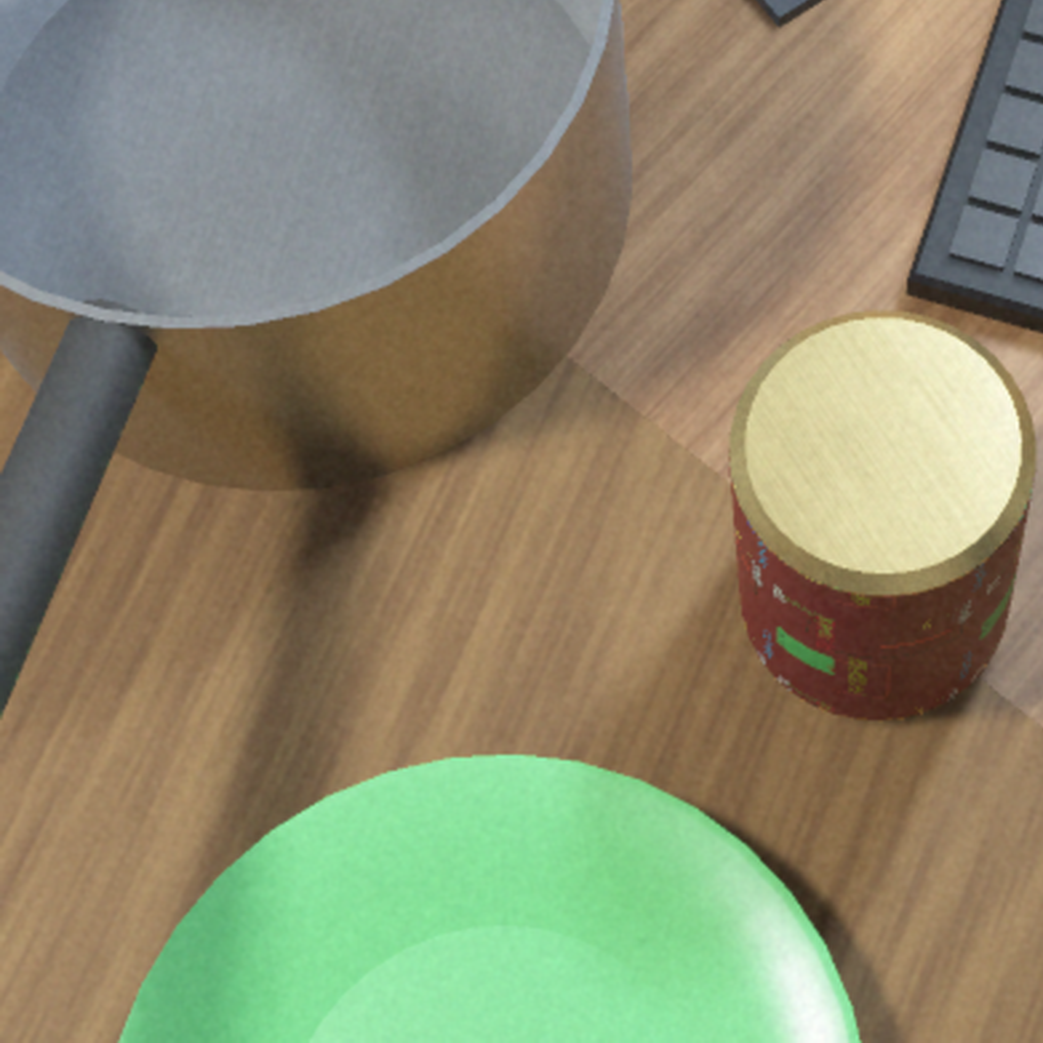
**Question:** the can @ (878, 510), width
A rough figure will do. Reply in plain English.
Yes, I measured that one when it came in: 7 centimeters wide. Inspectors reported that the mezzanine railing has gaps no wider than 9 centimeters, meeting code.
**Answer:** 7 centimeters

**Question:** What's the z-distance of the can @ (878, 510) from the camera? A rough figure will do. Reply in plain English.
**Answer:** The depth is 67 centimeters.

